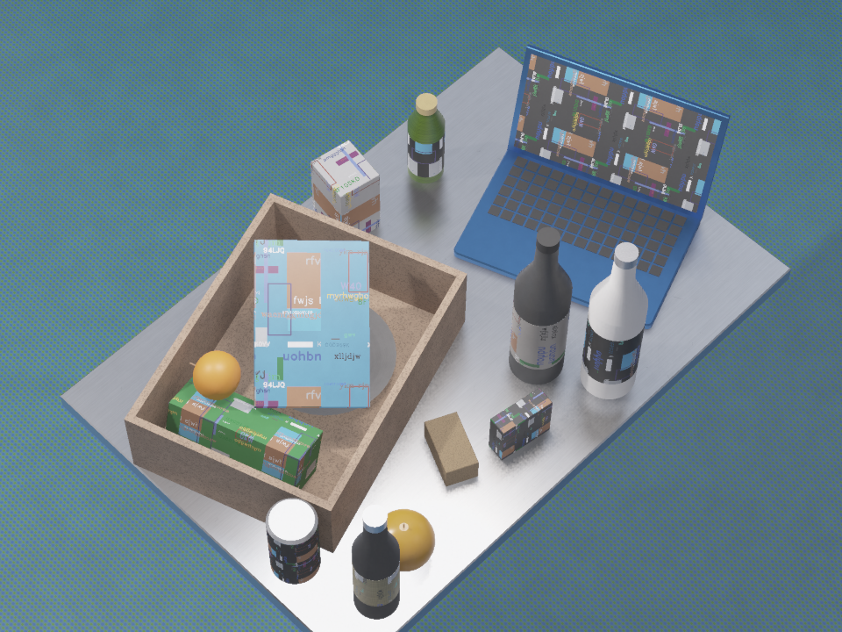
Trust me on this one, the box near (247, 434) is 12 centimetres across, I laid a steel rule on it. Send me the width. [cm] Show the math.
Physical span = 12.0 cm (your figure)
No estimate is needed, so the answer is 12.0 cm.
